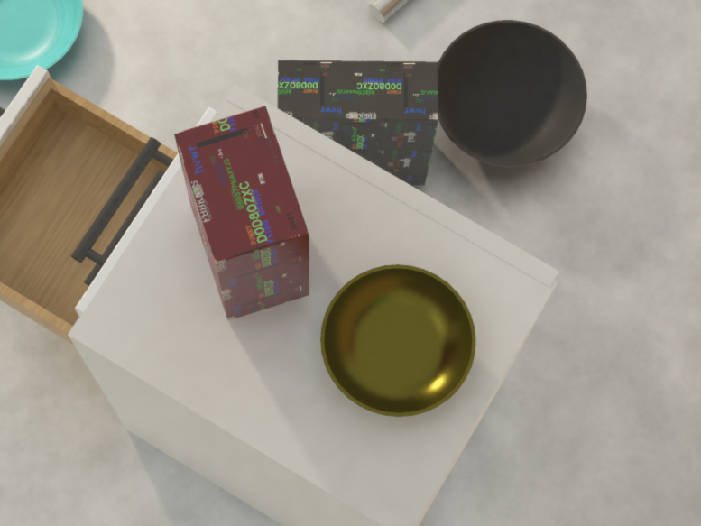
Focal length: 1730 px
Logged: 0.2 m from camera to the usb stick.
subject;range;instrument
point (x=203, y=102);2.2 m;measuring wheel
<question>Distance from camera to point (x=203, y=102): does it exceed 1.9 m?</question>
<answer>yes</answer>
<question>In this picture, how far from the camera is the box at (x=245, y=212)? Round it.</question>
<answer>1.4 m</answer>
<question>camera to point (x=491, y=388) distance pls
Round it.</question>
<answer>1.6 m</answer>
